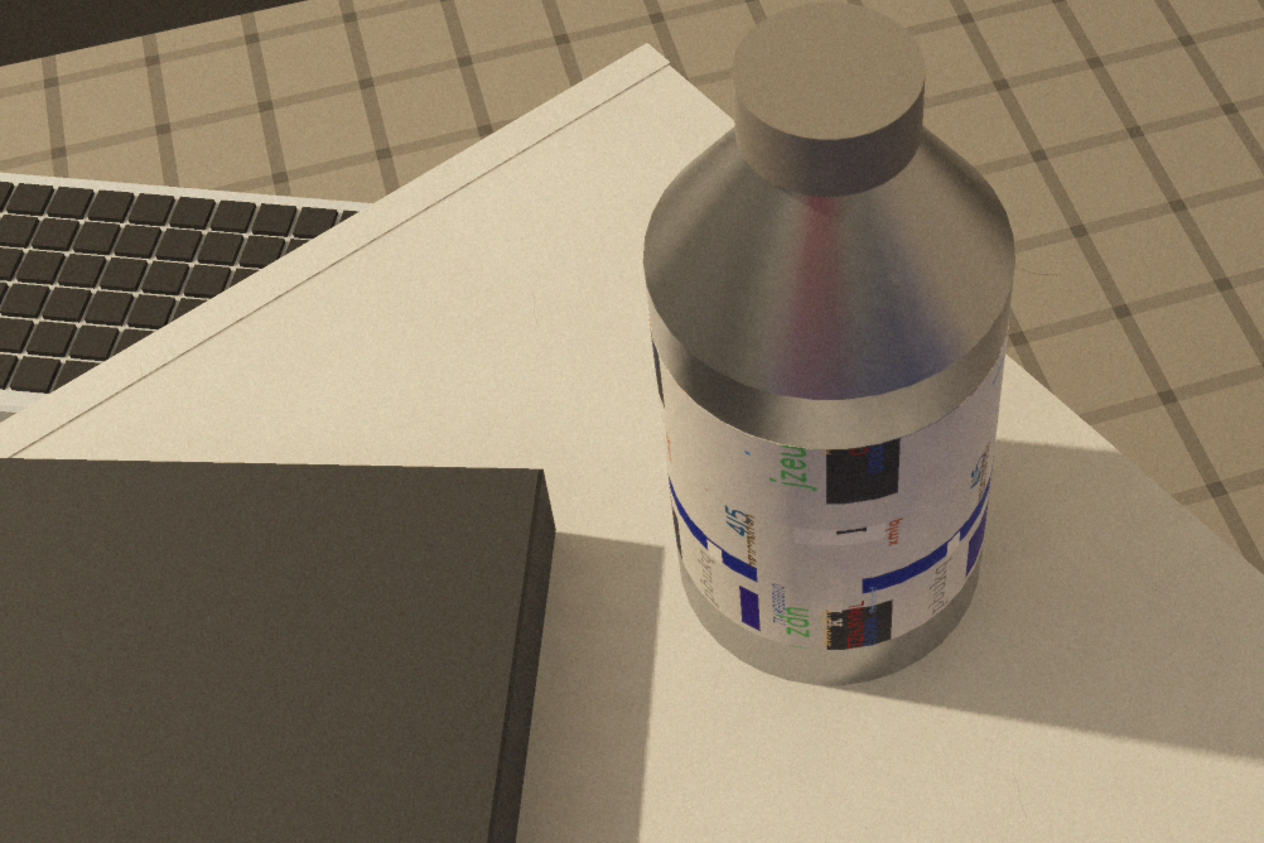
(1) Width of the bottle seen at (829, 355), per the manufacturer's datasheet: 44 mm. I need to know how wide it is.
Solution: 44 mm
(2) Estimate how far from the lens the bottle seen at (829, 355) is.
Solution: 227 mm
